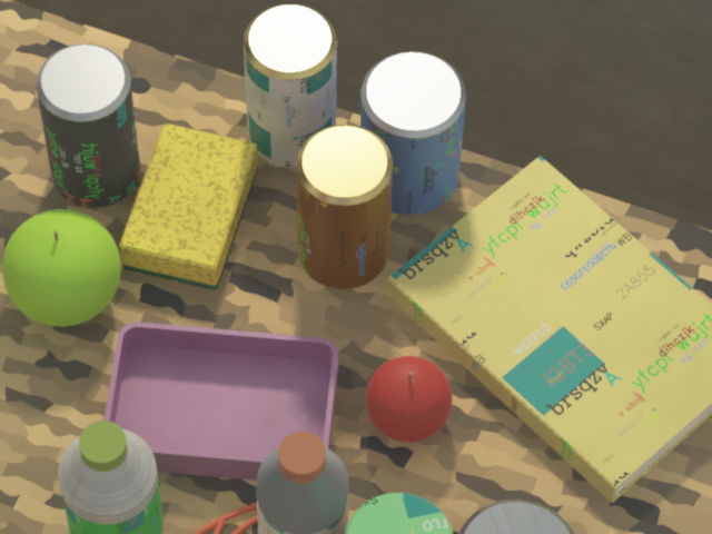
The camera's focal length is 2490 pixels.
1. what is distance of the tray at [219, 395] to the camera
About 5.7 ft.
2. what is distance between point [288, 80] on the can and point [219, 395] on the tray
About 0.7 ft.
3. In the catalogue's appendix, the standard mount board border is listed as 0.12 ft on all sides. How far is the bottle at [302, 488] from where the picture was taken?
About 5.2 ft.
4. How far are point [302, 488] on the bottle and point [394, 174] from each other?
About 1 ft.
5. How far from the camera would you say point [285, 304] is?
About 5.9 ft.
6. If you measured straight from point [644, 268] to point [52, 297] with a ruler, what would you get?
About 1.4 ft.
